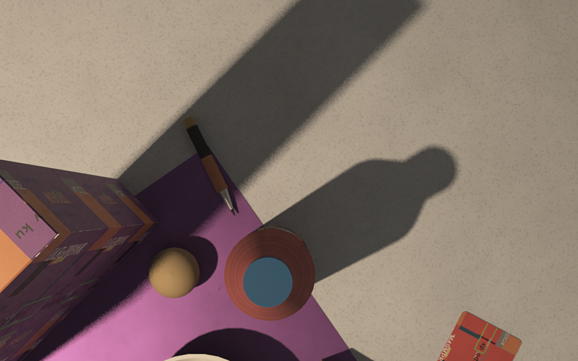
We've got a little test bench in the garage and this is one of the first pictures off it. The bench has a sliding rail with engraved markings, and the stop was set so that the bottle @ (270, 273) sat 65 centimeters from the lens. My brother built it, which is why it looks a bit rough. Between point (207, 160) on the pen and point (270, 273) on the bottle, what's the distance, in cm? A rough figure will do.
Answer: Around 25 centimeters.
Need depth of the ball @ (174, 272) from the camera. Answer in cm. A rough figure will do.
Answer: Around 83 centimeters.
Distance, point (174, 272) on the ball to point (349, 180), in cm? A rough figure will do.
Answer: Around 21 centimeters.
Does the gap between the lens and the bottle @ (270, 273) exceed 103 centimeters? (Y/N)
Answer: N.
